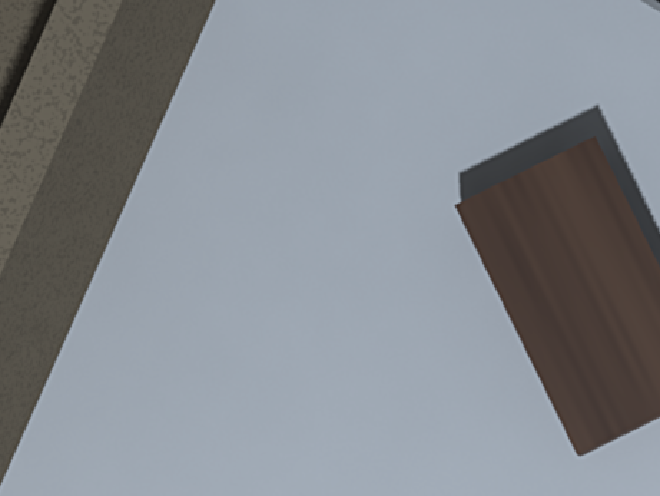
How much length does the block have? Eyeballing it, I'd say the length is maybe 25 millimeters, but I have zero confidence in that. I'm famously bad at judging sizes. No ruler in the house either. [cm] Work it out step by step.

Distance ≈ 64.5 cm
Endpoints: (525, 171), (648, 422)
Size in the image = √((648 - 525)² + (422 - 171)²) = 280 px
Focal length ≈ 2980 px
Actual size = distance × size in the image / focal length = 64.5 × 280 / 2980 = 6.1 cm
